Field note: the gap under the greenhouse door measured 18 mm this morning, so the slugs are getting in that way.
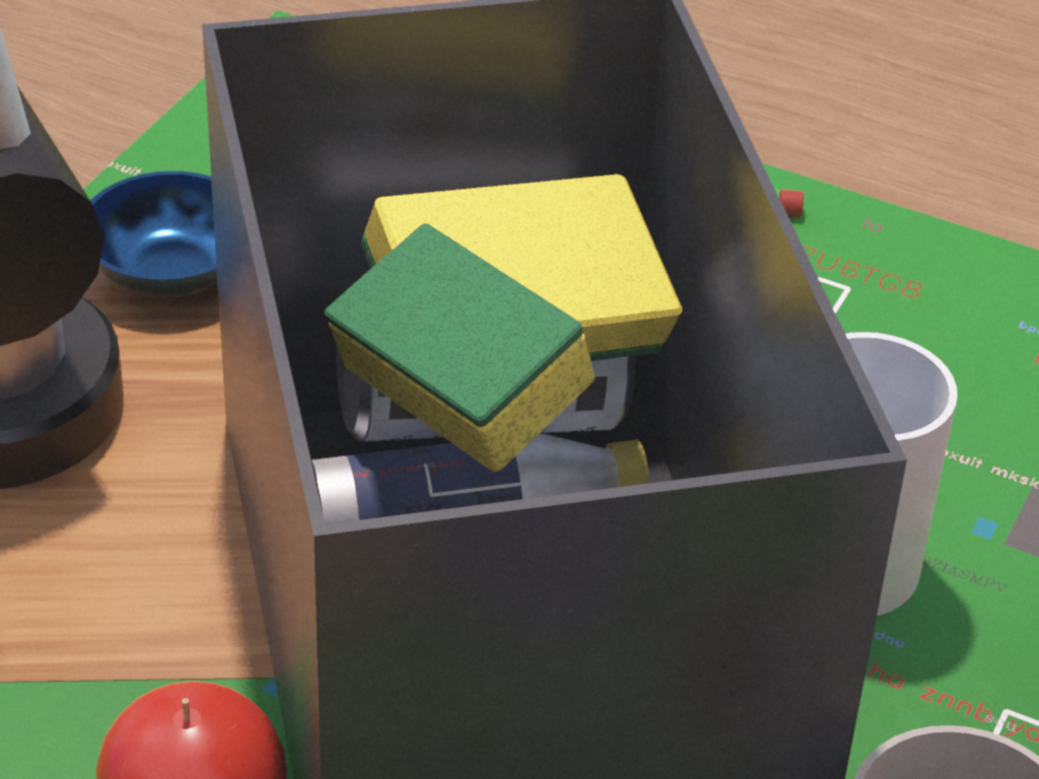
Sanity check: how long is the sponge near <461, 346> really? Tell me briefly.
Somewhere around 92 mm.
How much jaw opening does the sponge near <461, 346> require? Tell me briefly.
Maybe 64 mm.
